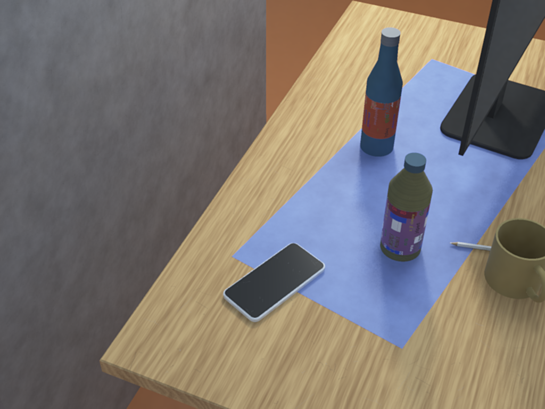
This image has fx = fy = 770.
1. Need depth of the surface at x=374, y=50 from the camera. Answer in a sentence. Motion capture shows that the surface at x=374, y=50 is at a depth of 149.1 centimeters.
It's 149.1 centimeters away.
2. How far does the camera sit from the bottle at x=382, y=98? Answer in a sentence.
The depth is 117.9 centimeters.
